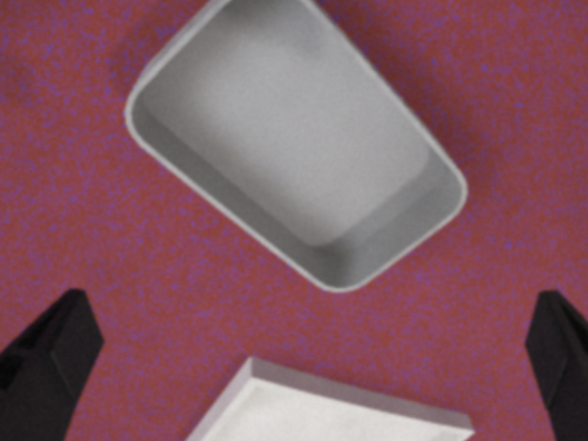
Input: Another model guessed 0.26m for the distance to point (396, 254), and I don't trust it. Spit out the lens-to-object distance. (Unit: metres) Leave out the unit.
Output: 0.213
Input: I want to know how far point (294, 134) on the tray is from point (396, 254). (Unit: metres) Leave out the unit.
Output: 0.063
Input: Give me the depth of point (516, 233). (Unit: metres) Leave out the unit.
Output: 0.244
